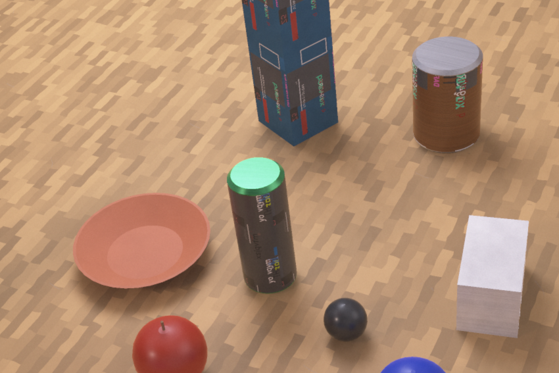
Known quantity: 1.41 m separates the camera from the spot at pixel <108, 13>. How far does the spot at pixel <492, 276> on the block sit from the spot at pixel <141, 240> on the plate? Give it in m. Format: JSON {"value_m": 0.37}
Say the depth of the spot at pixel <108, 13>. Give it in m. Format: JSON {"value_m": 1.41}
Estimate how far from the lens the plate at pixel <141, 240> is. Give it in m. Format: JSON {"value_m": 1.02}
